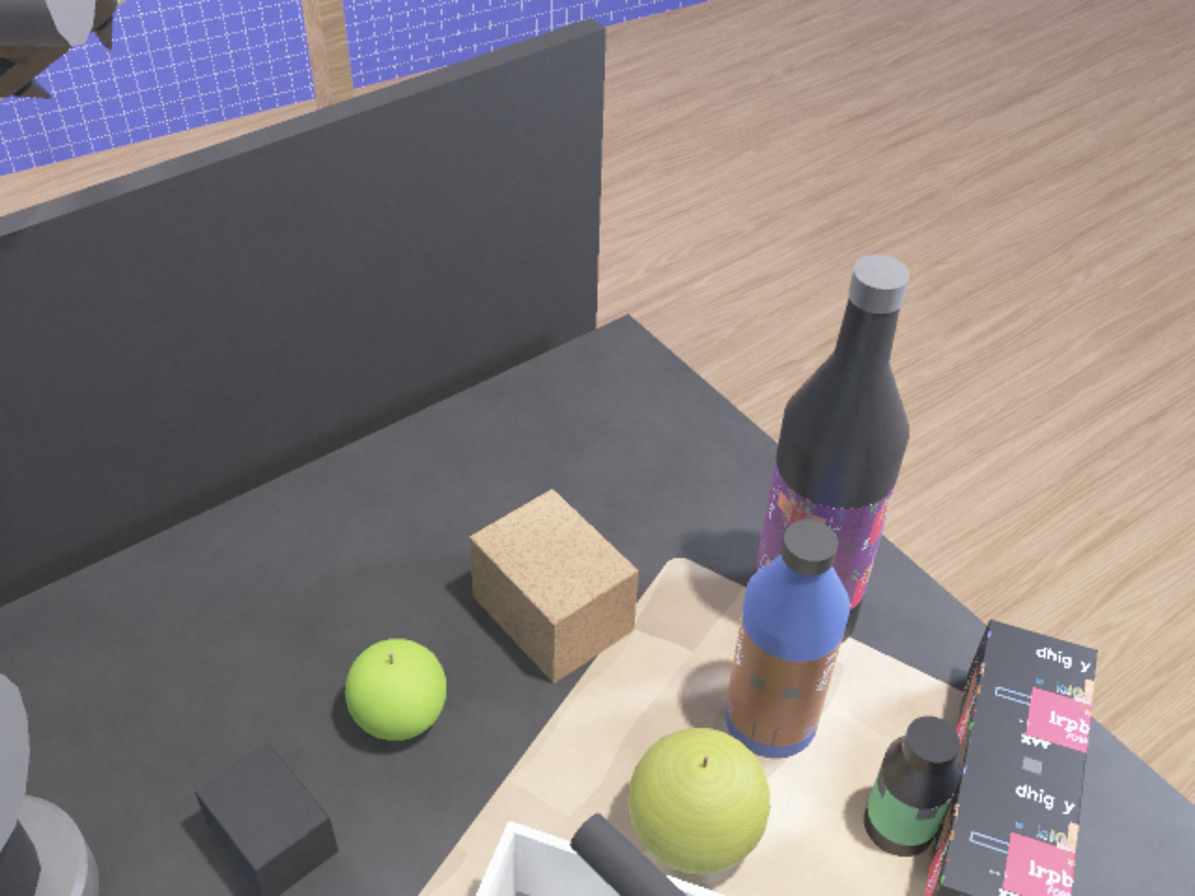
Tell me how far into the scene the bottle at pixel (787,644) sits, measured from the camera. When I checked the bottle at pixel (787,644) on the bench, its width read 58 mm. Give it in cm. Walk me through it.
Actual size ≈ 5.8 cm (as stated)
Opposite edges: (740, 629), (839, 648)
Apparent size = √((839 - 740)² + (648 - 629)²) = 101 px
Focal length ≈ 1280 px
Distance from the camera = focal length · actual size / apparent size = 1280 · 5.8 / 101 = 73.5 cm
